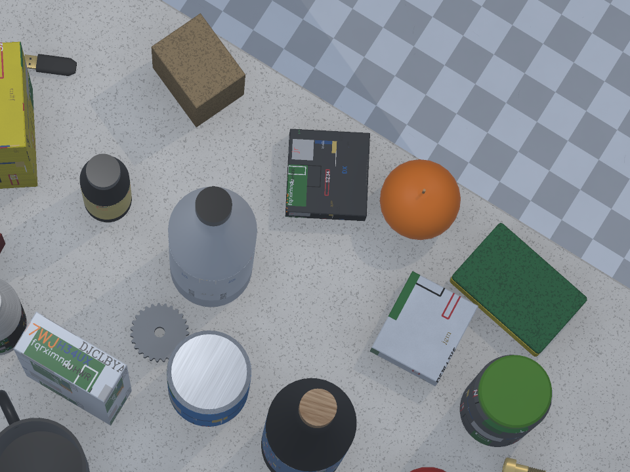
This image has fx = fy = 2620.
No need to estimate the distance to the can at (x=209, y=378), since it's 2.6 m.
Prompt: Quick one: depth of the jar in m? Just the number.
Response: 2.57

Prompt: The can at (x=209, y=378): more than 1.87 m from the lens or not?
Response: Yes.

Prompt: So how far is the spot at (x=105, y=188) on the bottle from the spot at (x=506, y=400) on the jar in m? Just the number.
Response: 0.45

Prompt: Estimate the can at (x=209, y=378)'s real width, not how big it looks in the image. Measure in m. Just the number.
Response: 0.08

